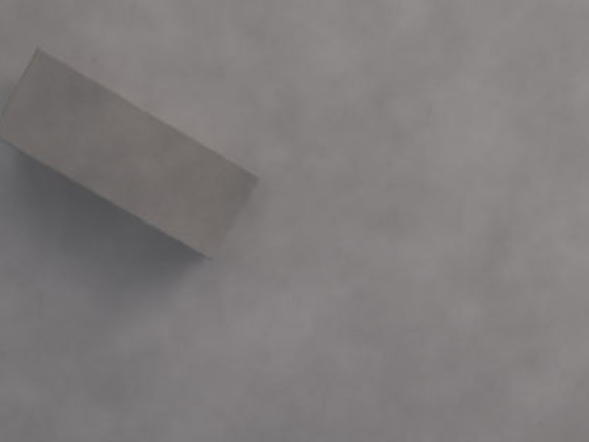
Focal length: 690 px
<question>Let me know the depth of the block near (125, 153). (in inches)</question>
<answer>about 13 in</answer>
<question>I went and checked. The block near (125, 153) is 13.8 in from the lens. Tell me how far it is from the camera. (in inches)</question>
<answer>13.8 in</answer>
